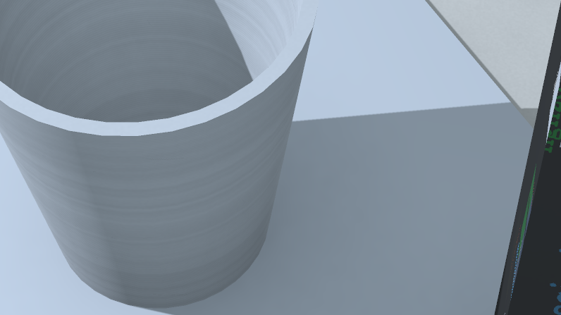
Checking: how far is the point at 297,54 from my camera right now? Approximately 264 mm
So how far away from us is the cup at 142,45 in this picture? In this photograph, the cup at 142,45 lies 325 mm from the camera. 325 mm
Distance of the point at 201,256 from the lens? Approximately 302 mm
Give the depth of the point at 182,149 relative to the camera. Approximately 261 mm
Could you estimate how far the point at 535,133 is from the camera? Approximately 249 mm
